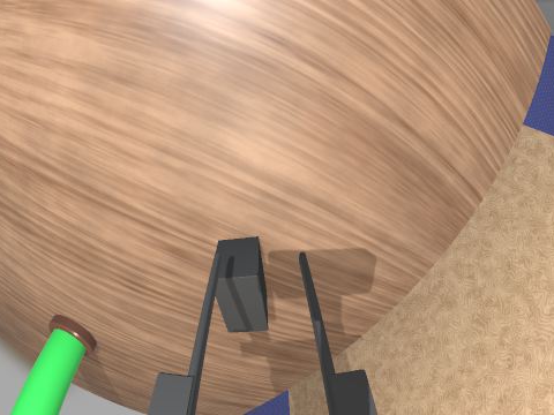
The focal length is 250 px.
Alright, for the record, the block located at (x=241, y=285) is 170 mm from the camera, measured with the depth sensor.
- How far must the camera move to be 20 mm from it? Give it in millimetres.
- 150 mm
